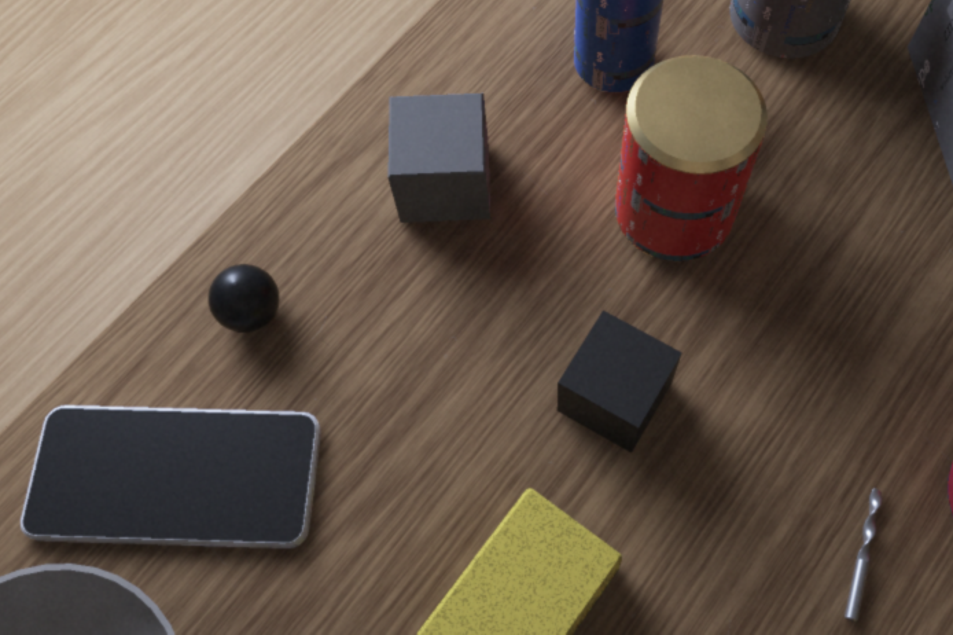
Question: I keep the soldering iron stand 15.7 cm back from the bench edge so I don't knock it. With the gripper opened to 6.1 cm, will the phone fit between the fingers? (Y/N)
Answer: N

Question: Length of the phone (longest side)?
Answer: 15.6 cm

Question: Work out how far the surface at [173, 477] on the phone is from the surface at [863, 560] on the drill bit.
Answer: 37.4 cm

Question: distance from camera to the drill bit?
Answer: 53.7 cm

